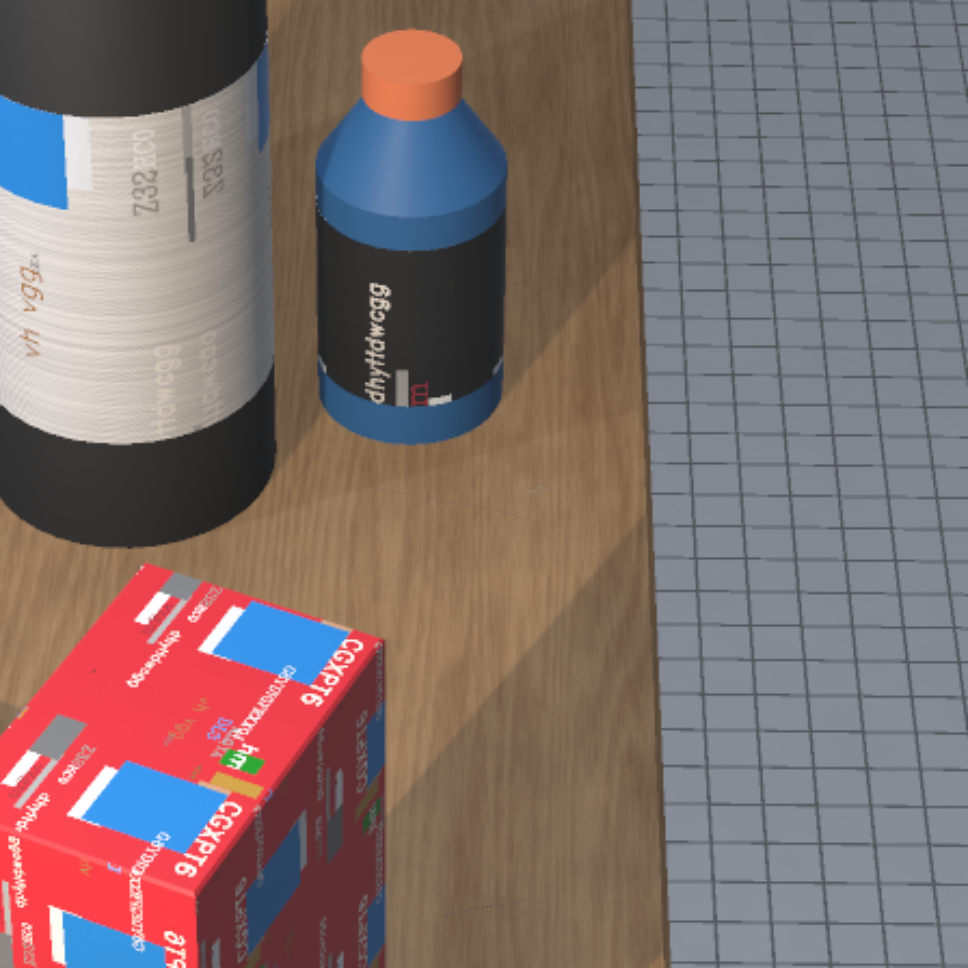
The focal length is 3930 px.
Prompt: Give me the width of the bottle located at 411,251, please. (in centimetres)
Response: 6 cm

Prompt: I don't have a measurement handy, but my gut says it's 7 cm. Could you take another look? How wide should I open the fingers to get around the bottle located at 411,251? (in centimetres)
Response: 6 cm

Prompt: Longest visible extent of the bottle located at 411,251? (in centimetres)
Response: 13 cm

